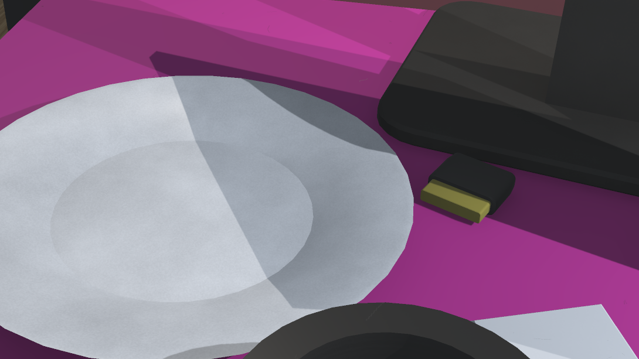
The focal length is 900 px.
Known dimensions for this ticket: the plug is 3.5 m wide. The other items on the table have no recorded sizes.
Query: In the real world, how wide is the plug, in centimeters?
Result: 3.5 m can't be right. It looks like about 3.5 cm.
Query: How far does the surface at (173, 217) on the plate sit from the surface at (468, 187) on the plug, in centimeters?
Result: 13.3 cm
